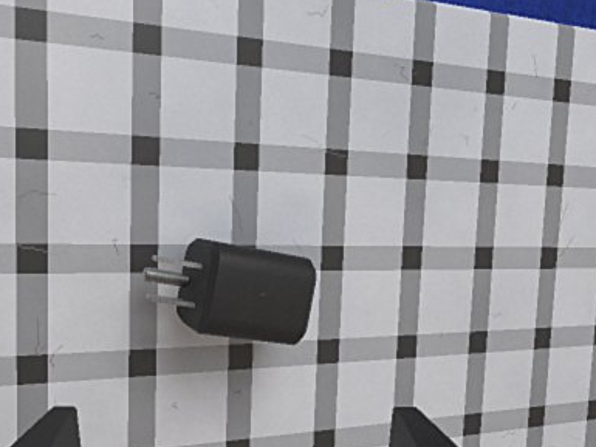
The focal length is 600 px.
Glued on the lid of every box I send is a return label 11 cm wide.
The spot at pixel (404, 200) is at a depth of 25.3 cm.
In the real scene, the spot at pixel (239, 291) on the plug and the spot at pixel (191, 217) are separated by 4.2 cm, point to point.
